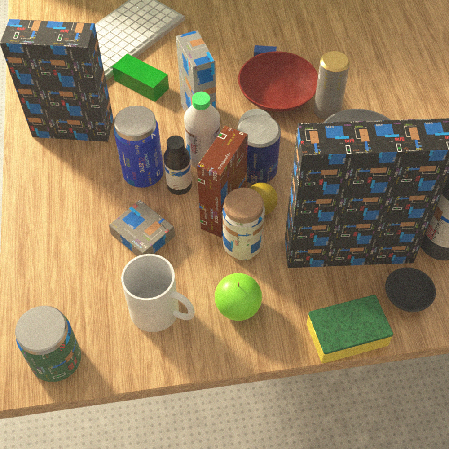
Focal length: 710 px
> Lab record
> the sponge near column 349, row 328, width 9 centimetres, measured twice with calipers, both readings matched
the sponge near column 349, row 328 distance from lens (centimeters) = 121.5
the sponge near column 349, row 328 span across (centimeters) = 9
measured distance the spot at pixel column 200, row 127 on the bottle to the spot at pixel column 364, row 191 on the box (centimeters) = 37.6
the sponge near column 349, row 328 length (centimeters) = 13.2
